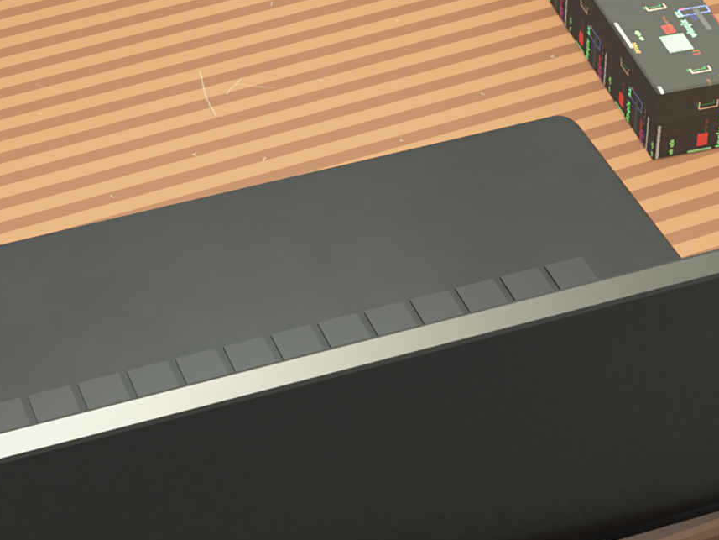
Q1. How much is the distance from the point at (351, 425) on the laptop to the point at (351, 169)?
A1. My estimate is 35.1cm.

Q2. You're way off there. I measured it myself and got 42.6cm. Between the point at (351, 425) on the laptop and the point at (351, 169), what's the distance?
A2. It comes to 42.6cm.

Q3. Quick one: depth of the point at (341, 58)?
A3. The depth is 123.7cm.

